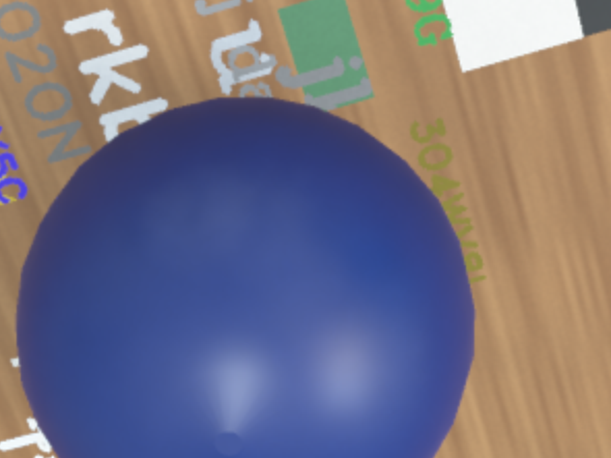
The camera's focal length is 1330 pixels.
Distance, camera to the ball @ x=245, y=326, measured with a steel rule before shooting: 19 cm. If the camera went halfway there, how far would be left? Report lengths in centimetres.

9.5 cm.

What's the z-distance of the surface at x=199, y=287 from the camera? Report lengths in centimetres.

19.1 cm.

